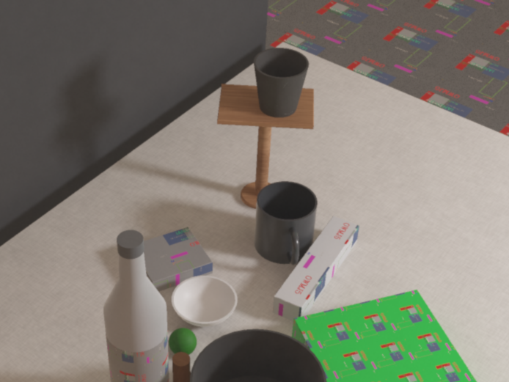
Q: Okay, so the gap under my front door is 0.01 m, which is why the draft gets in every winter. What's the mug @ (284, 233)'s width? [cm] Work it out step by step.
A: Distance from the camera ≈ 142.2 cm
Endpoints: (255, 219), (314, 225)
Size in pixels = sqrt((314 - 255)^2 + (225 - 219)^2) = 59 px
Focal length ≈ 950 px
Actual size = distance from the camera * size in pixels / focal length = 142.2 * 59 / 950 = 8.8 cm
